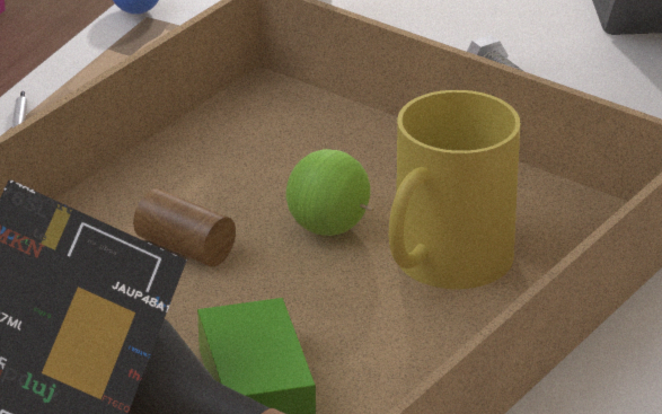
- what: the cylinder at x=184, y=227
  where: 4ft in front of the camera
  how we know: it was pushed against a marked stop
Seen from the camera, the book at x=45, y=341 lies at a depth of 3ft.
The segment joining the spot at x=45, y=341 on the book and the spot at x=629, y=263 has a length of 1ft.
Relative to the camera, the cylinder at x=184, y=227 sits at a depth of 4ft.
